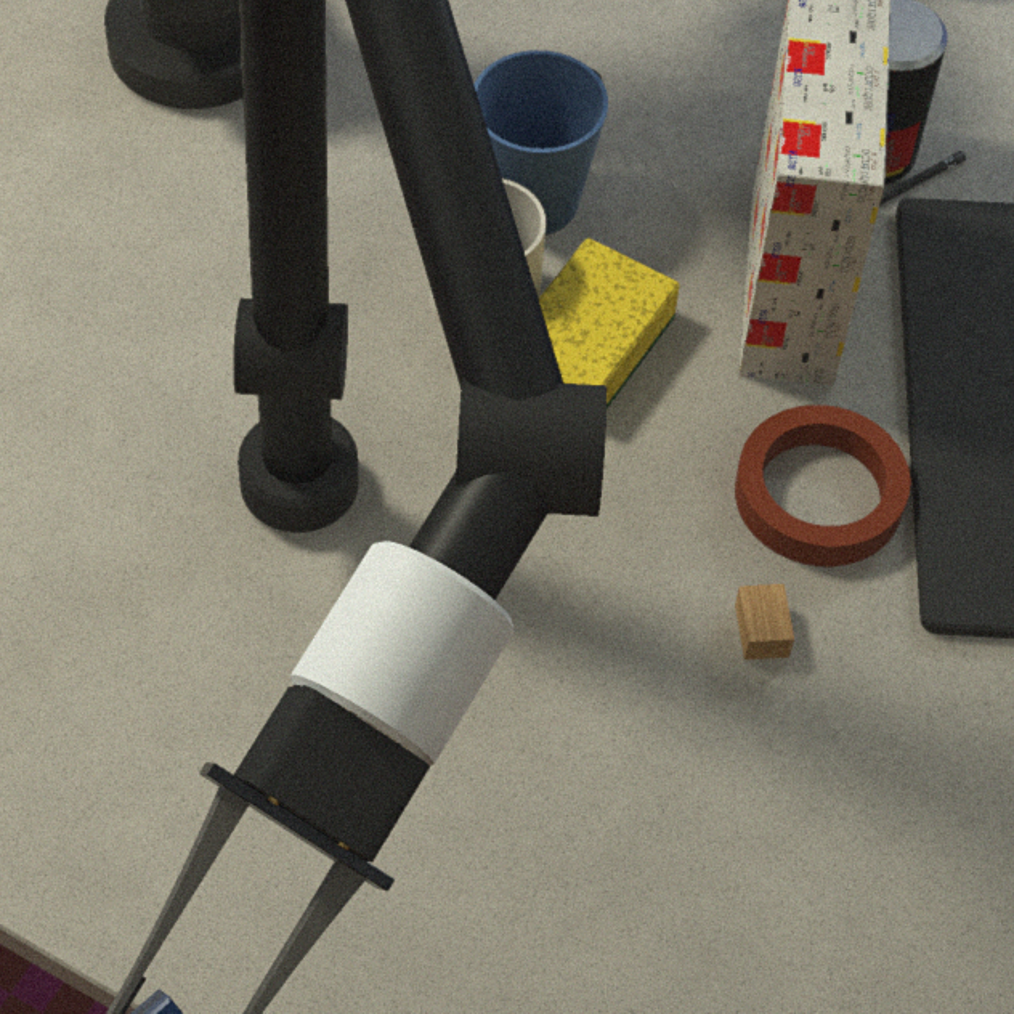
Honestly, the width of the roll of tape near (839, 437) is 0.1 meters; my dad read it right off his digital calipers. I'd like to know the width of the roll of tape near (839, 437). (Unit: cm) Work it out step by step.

Real size: about 10.0 cm (as stated)
No estimate is needed, so the answer is 10.0 cm.
